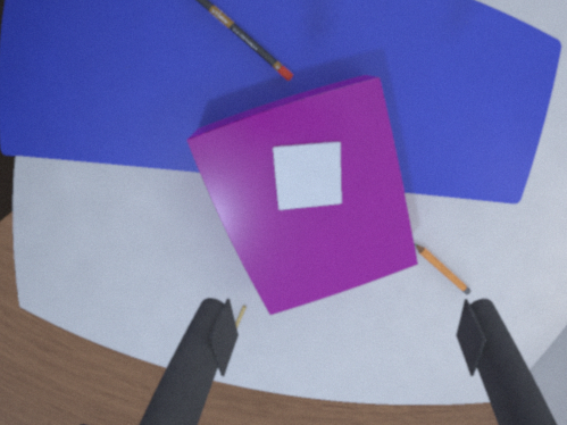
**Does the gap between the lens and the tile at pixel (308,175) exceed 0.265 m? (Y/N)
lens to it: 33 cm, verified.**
Y

